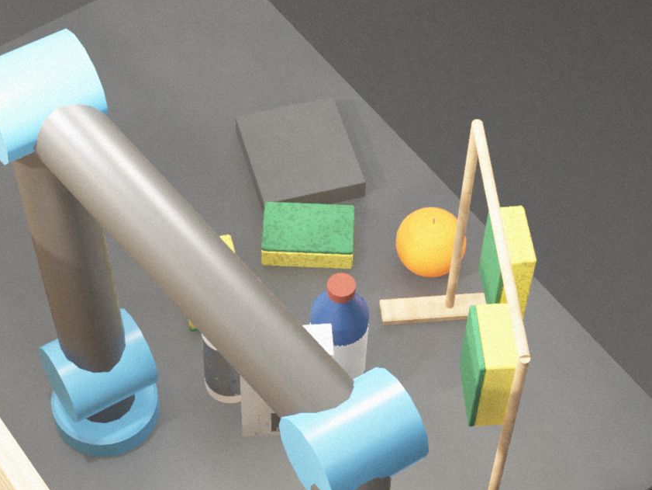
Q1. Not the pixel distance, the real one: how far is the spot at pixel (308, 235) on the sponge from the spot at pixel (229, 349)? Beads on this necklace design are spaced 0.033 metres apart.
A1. 0.54 metres.

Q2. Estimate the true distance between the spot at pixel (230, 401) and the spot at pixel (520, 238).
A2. 0.43 metres.

